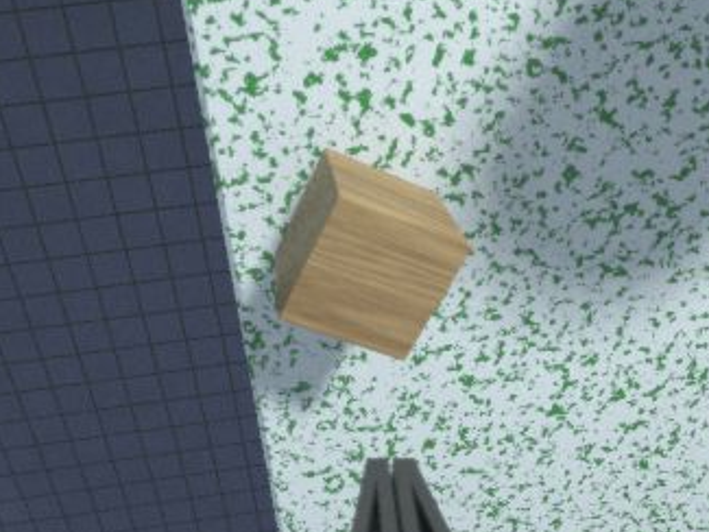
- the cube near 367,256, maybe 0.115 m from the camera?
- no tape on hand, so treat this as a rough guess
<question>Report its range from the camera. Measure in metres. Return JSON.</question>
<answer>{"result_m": 0.158}</answer>
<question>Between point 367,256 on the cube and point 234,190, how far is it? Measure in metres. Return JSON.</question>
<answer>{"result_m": 0.047}</answer>
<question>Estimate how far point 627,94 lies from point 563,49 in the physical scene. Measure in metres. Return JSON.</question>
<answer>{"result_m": 0.023}</answer>
